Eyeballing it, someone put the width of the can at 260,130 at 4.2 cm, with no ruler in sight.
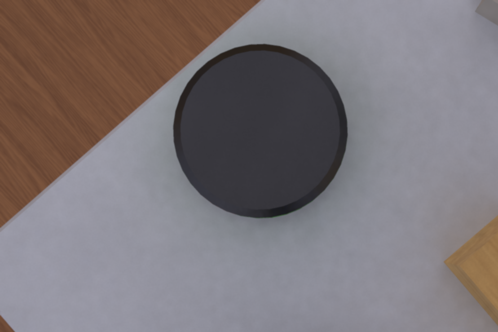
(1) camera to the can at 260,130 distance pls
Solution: About 46.2 cm.
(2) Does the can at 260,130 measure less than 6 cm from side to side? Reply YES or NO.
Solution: NO
